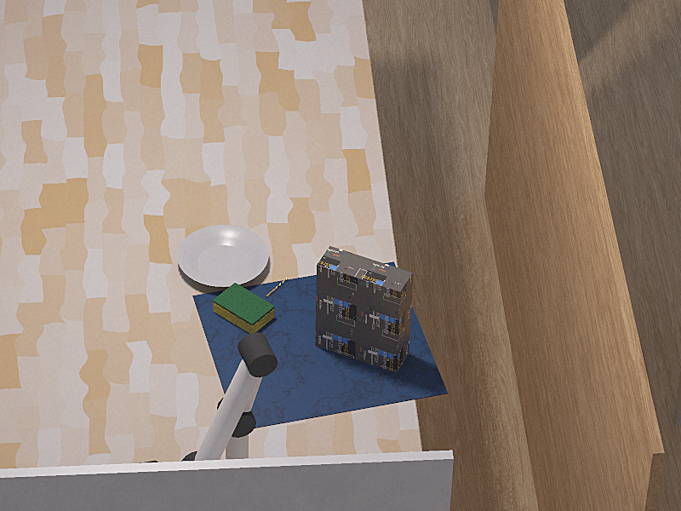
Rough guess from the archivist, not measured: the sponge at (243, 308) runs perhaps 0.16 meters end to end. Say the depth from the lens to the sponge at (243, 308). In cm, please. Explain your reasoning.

Actual size ≈ 11.0 cm
Edge pixels: (220, 294), (267, 322)
Apparent size = √((267 - 220)² + (322 - 294)²) = 55 px
Focal length ≈ 2650 px
Distance = focal length · actual size / apparent size = 2650 · 11.0 / 55 = 530.0 cm
